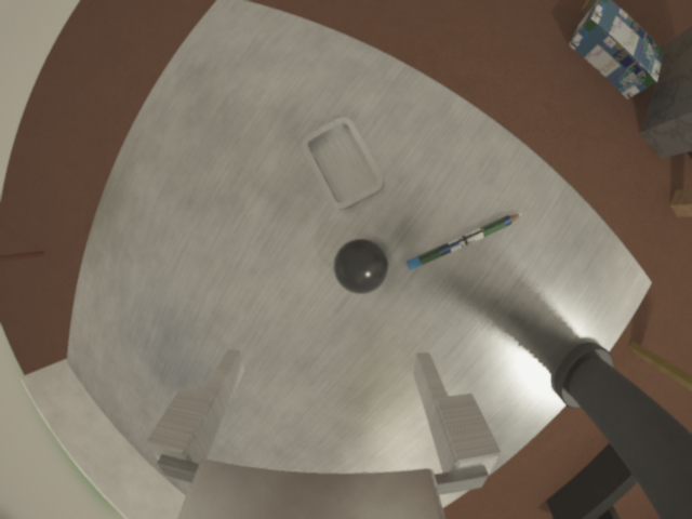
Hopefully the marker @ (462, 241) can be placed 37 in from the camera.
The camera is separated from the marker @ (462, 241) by 11.8 in.
